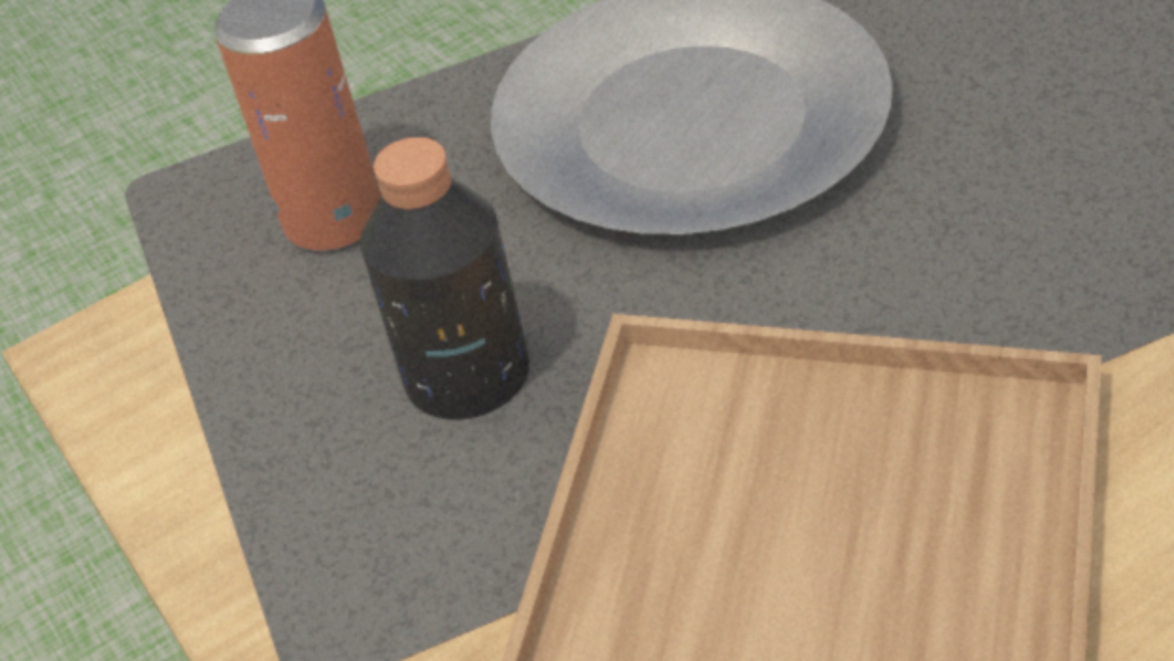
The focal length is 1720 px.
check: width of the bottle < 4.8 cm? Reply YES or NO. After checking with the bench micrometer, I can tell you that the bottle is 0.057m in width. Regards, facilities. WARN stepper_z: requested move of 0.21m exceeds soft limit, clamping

NO

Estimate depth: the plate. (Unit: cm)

The camera is 90.9 cm from the plate.

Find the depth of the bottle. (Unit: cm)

It's 71.9 cm away.

